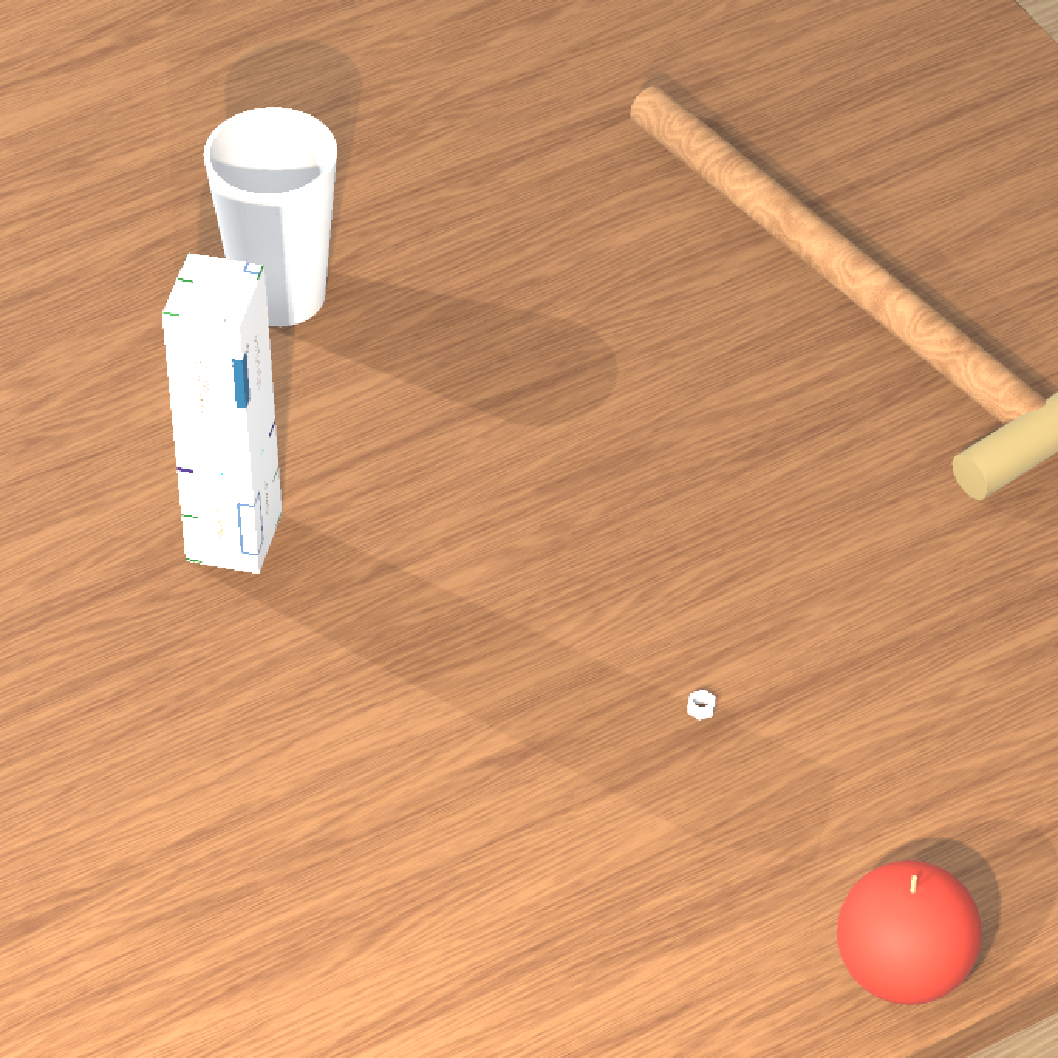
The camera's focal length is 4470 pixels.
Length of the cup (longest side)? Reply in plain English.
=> The true length of the cup, not its pixel size, is 0.4 feet.
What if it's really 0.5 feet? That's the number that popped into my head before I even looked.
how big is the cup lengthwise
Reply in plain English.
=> The true length of the cup, not its pixel size, is 0.4 feet.
